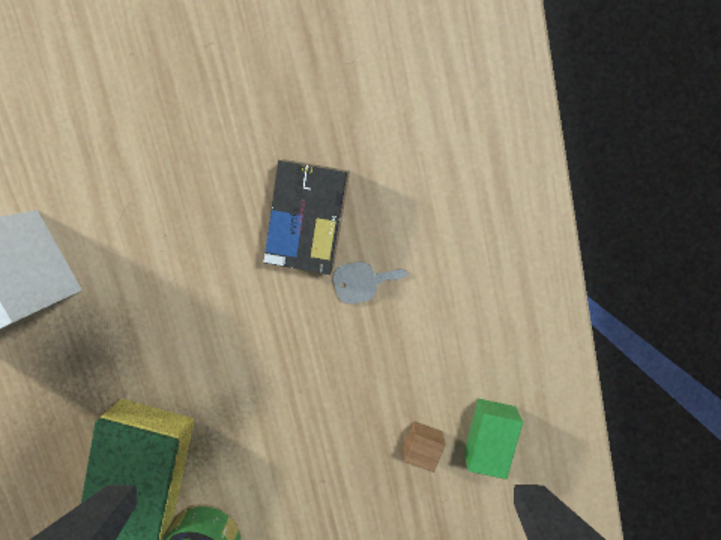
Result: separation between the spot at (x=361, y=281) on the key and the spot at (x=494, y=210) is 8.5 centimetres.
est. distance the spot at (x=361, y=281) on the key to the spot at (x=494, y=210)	8.5 centimetres
